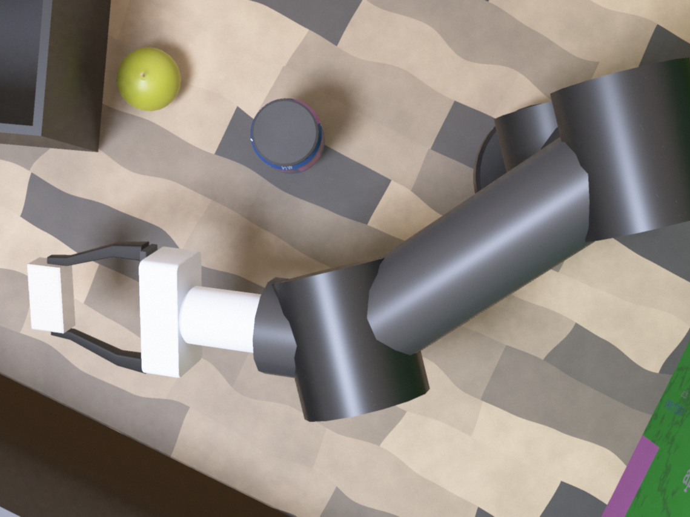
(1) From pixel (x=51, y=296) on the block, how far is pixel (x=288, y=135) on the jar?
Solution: 250mm.
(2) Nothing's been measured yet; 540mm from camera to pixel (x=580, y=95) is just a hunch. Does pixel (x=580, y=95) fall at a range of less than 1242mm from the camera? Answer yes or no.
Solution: Yes.
